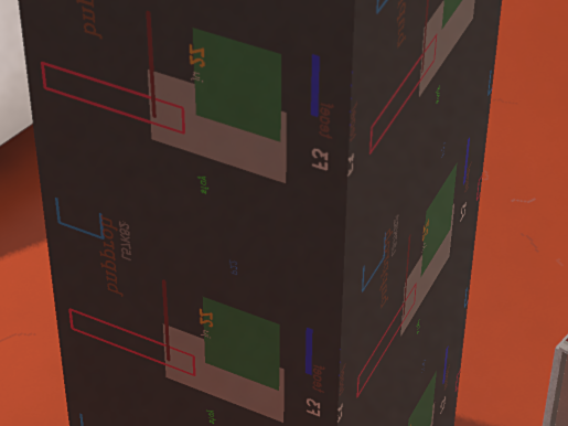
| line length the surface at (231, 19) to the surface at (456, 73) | 7.1 centimetres. |
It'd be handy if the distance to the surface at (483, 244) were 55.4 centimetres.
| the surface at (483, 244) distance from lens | 51.3 centimetres. |
